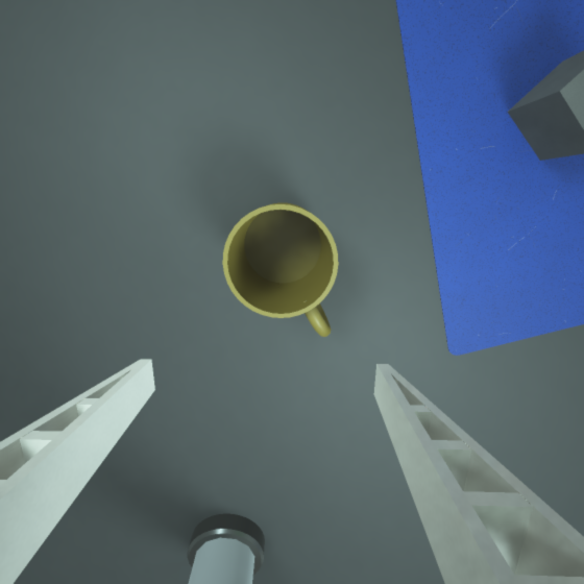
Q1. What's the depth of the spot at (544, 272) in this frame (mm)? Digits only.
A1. 289

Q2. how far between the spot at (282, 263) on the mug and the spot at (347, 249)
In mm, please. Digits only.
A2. 61

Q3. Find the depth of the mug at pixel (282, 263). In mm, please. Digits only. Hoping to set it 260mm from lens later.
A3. 280

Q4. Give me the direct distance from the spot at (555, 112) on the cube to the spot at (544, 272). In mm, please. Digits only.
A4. 140

